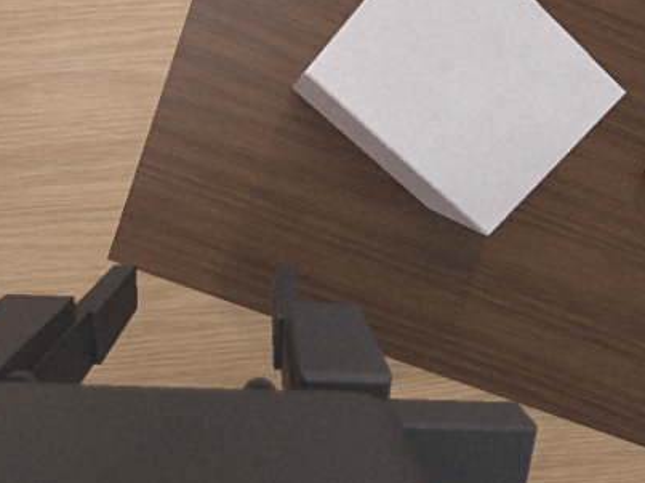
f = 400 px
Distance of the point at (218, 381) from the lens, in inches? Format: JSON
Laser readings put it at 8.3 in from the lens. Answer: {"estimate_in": 8.3}
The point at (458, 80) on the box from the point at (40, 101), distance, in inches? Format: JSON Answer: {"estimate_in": 6.8}
